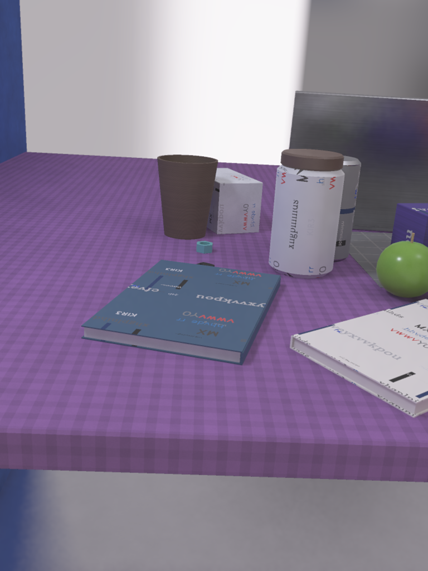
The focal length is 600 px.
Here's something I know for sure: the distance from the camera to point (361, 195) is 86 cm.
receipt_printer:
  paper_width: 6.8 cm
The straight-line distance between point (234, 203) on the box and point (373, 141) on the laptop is 20.7 cm.
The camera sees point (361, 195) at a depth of 86 cm.
